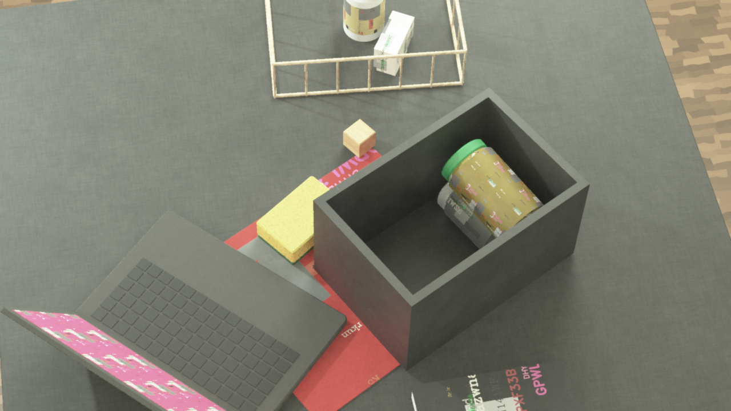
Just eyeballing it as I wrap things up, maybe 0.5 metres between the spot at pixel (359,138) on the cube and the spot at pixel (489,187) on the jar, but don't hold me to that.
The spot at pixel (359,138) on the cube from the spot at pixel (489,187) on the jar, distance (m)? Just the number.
0.26

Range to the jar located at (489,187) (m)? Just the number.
2.09

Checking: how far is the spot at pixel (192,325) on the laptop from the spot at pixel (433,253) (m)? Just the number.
0.35

